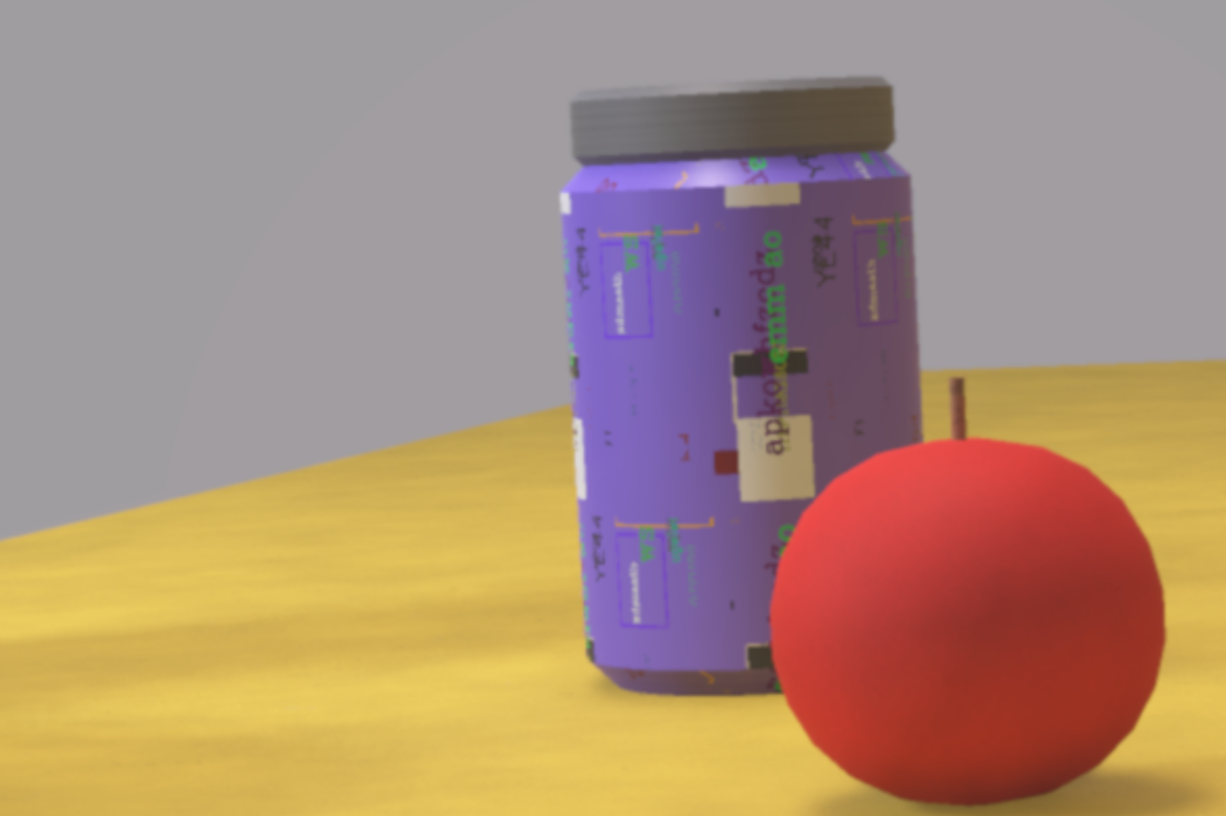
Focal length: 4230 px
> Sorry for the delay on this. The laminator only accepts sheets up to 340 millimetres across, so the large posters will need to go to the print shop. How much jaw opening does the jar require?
70 millimetres.
